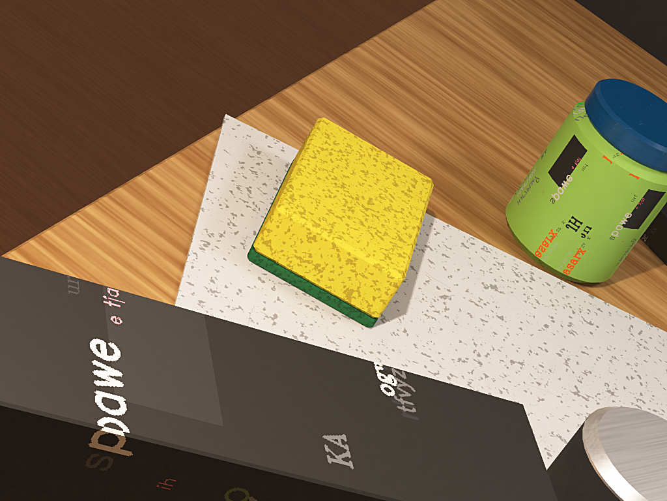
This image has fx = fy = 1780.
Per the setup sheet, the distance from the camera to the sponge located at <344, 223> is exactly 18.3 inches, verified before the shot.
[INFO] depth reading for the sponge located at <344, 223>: 18.3 inches
